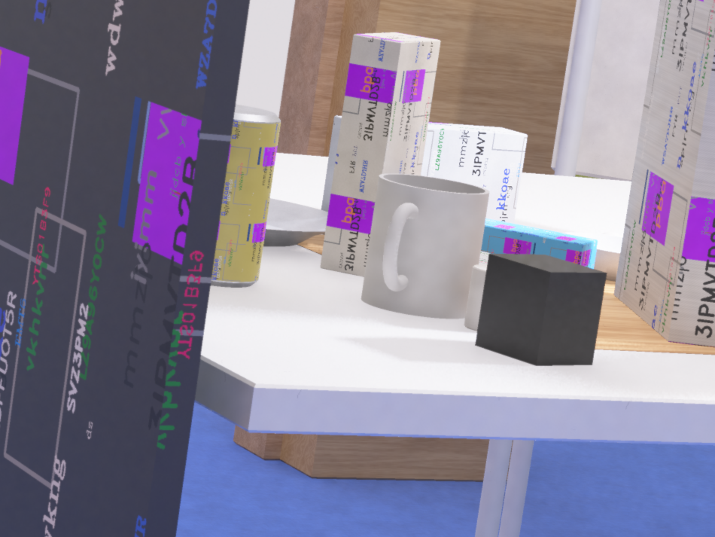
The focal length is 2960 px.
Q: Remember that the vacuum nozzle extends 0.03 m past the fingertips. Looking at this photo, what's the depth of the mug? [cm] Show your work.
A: Actual size ≈ 7.8 cm
Opposite edges: (369, 238), (479, 254)
Size in pixels = √((479 - 369)² + (254 - 238)²) = 111 px
Distance from the camera = focal length · actual size / size in pixels = 2960 · 7.8 / 111 = 208.0 cm
